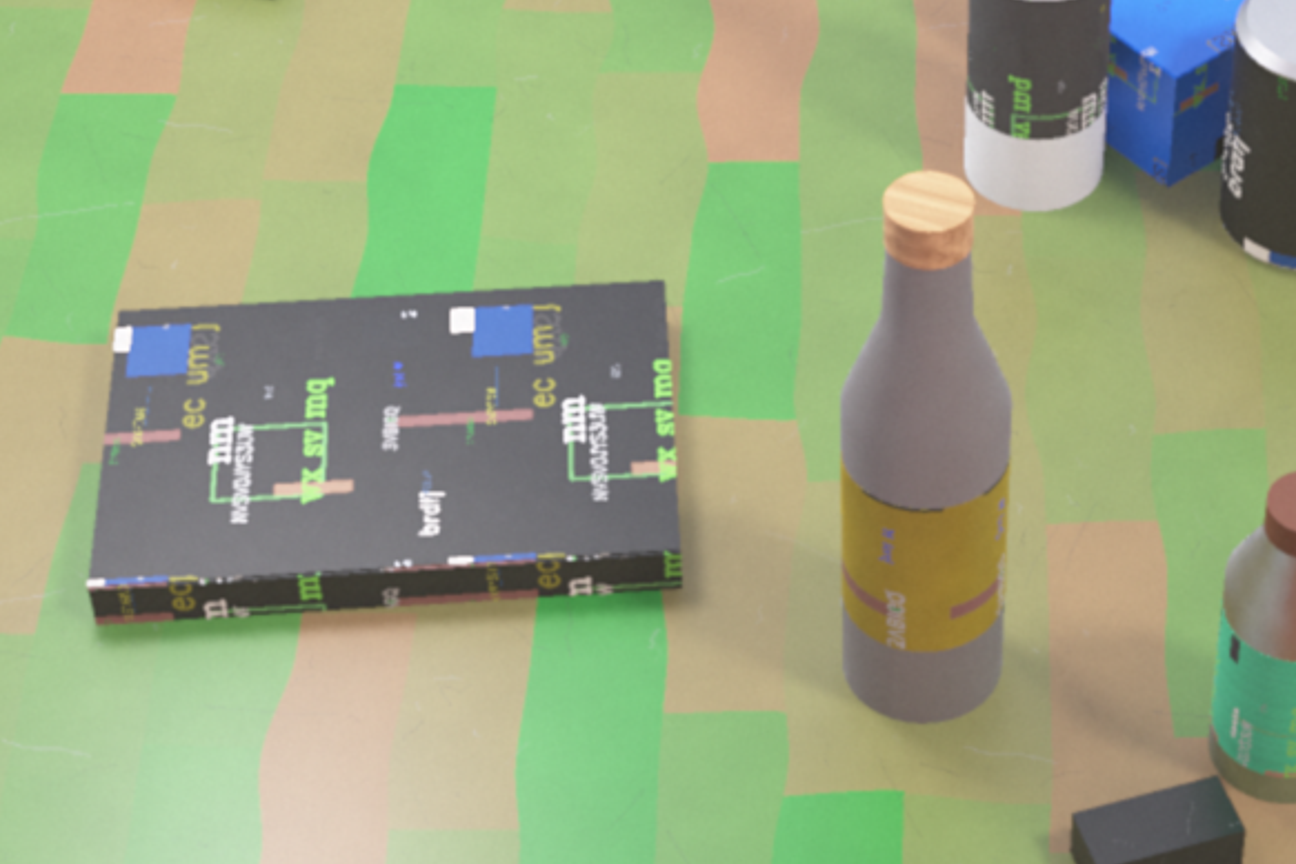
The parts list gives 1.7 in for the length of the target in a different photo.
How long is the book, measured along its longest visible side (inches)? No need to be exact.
9 in
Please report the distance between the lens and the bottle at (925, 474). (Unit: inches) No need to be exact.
47 in
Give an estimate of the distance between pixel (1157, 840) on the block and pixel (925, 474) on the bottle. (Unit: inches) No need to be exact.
6 in
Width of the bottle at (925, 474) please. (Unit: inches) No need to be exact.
2 in
